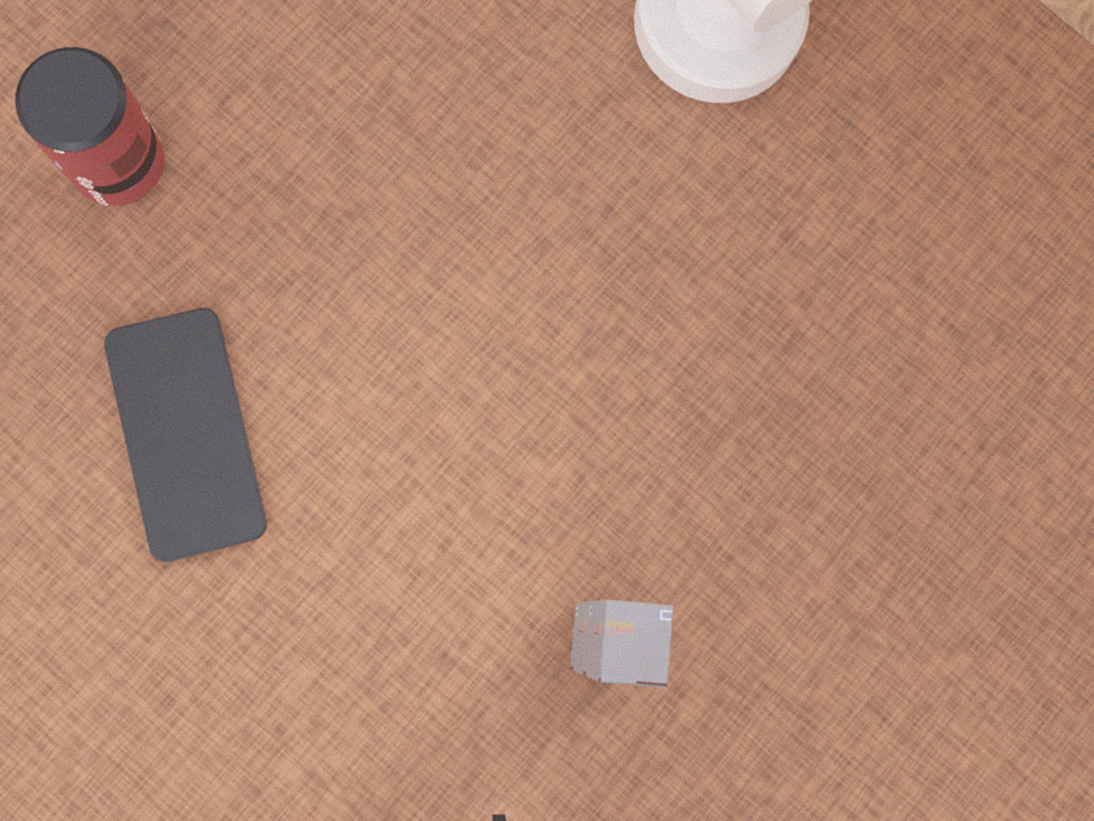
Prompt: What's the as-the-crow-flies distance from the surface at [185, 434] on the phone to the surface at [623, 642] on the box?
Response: 353 millimeters.

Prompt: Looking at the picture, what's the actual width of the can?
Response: 65 millimeters.

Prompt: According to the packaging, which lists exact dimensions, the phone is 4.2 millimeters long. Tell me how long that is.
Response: About 159 millimeters, going by the photo. Is 4.2 millimeters a typo?

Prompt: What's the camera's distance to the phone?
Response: 941 millimeters.

